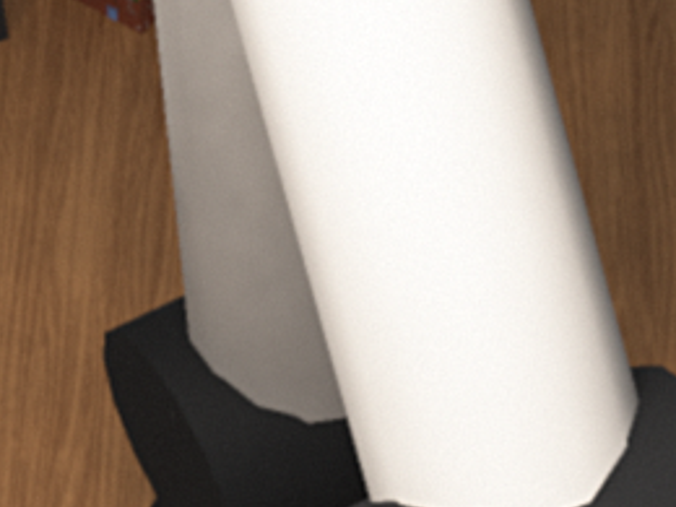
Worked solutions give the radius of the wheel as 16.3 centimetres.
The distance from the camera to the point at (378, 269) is 83.1 centimetres.
